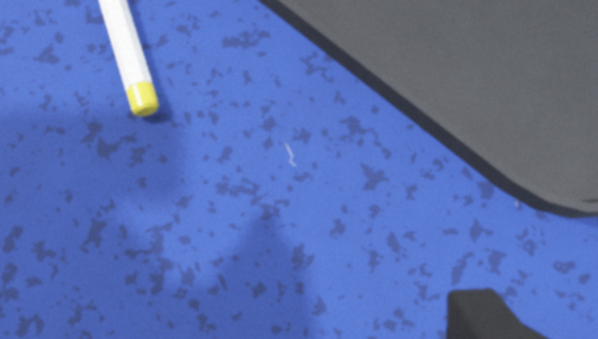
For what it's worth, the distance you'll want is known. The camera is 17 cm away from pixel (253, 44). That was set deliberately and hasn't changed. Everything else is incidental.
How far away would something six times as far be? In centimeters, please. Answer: 102 cm
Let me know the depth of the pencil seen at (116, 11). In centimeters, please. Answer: 16.2 cm
